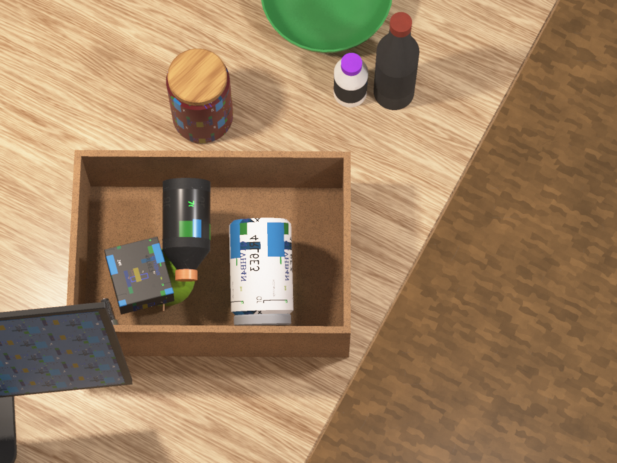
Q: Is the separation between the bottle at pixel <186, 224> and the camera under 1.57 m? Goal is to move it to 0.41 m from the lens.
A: no
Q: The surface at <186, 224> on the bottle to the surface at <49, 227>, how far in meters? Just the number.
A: 0.25
